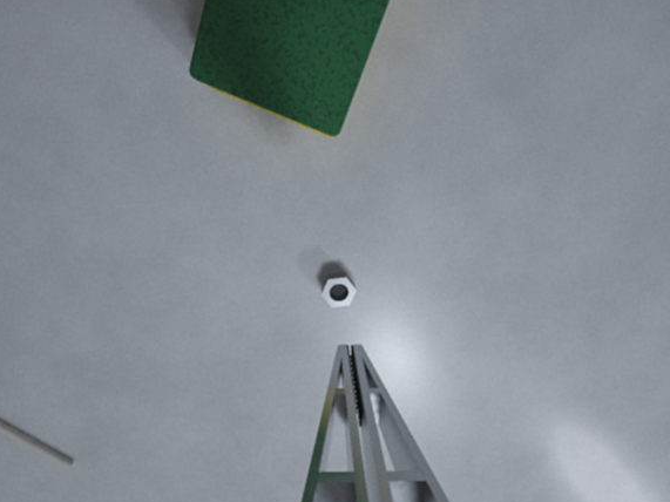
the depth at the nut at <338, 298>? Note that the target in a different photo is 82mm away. 215mm
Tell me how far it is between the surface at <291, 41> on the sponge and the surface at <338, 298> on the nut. 141mm
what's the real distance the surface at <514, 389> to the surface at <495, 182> 159mm
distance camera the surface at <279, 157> 192mm
